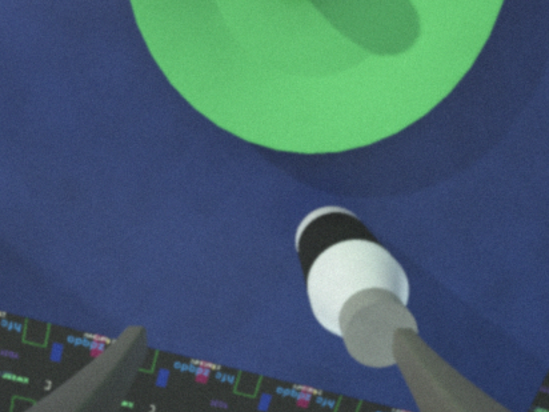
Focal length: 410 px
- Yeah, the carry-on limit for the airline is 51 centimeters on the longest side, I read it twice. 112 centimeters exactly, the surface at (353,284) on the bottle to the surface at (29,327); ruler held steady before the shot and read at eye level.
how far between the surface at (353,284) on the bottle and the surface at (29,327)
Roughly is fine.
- 112 centimeters
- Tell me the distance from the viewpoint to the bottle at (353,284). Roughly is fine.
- 18 centimeters
